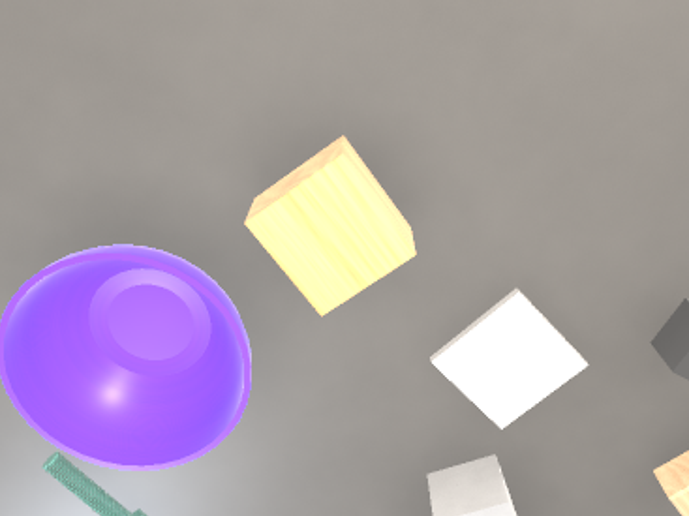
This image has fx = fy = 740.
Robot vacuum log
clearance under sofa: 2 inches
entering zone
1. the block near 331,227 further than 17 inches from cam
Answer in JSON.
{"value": false}
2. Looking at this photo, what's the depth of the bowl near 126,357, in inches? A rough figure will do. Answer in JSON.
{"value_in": 15}
